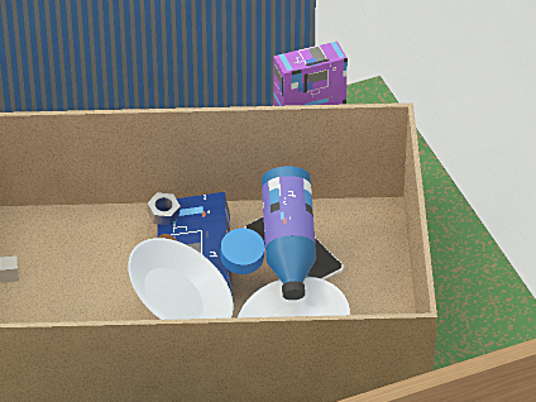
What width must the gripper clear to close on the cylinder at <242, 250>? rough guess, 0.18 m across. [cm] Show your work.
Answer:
Distance from the camera ≈ 327.3 cm
Edges: (221, 251), (263, 251)
Apparent size = 263 - 221 = 42 px
Focal length ≈ 2480 px
Real size = distance from the camera * apparent size / focal length = 327.3 * 42 / 2480 = 5.5 cm
